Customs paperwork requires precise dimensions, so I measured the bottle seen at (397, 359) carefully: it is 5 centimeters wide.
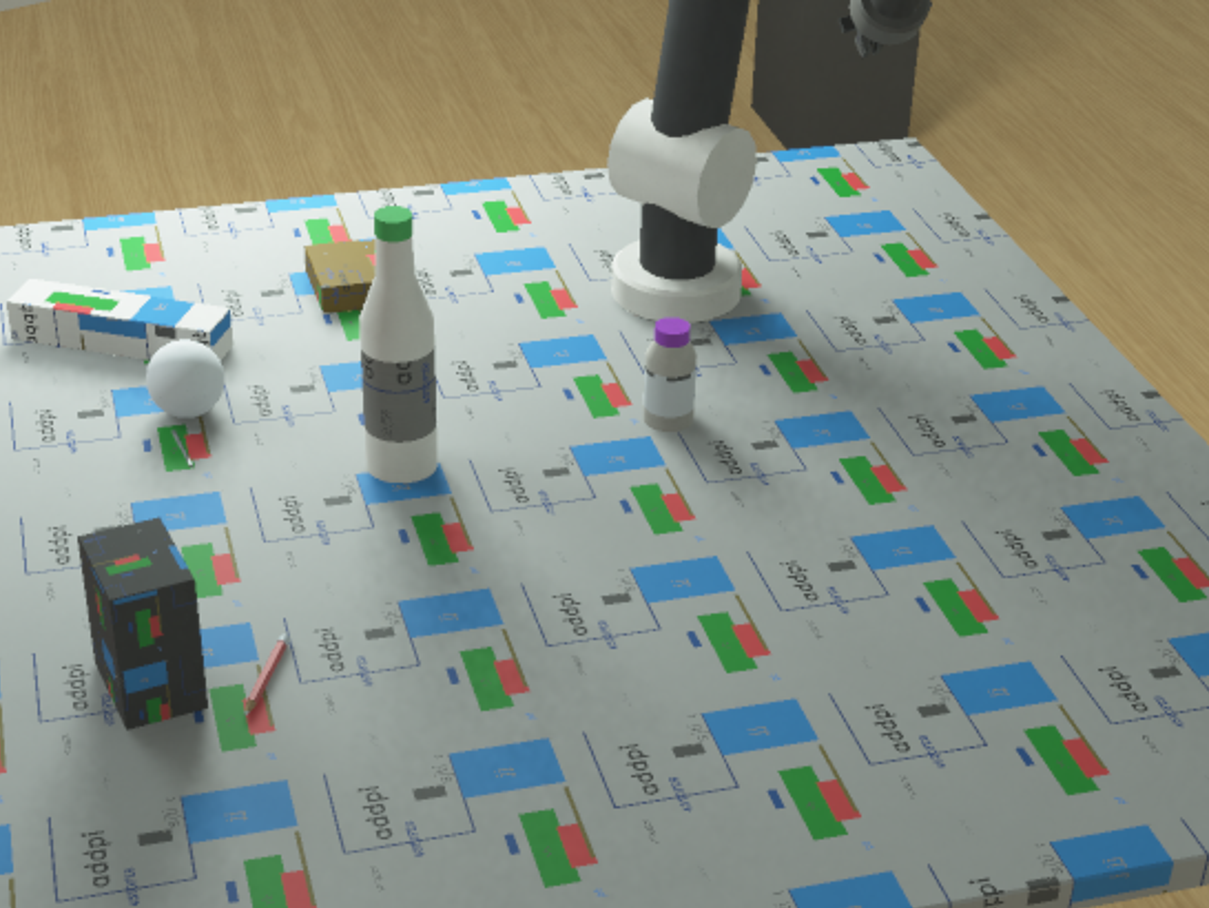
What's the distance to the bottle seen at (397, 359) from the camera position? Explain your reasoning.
Physical size = 5.0 cm, as given
Endpoints: (362, 345), (433, 342)
Apparent size = √((433 − 362)² + (345 − 342)²) = 71 px
Focal length ≈ 2130 px
Distance from the camera = focal length × physical size / apparent size = 2130 × 5.0 / 71 = 150.0 cm
